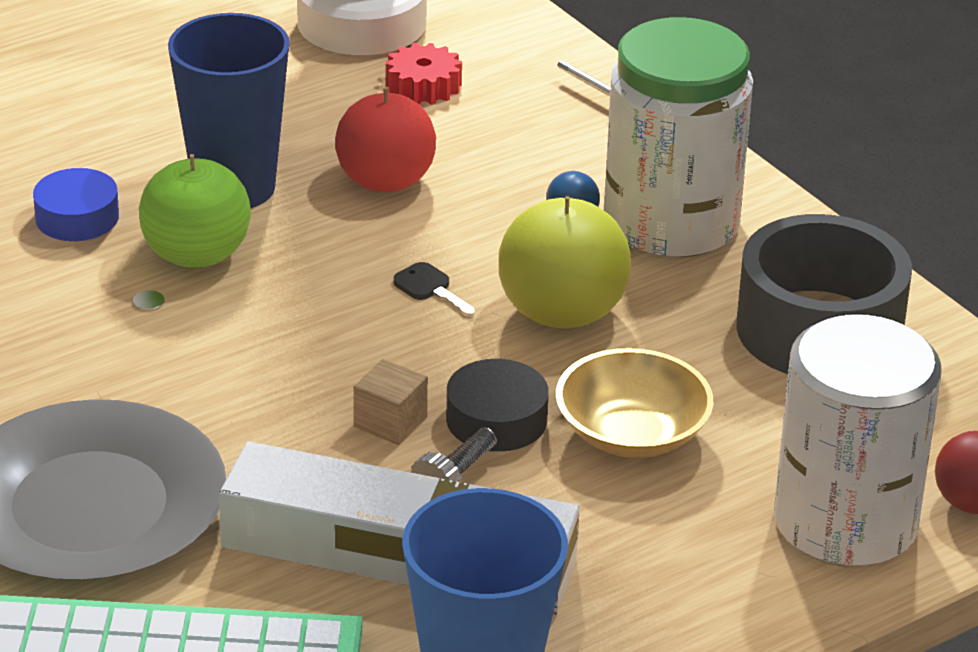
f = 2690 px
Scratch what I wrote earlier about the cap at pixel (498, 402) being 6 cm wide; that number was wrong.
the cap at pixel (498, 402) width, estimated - 5 cm
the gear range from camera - 172 cm
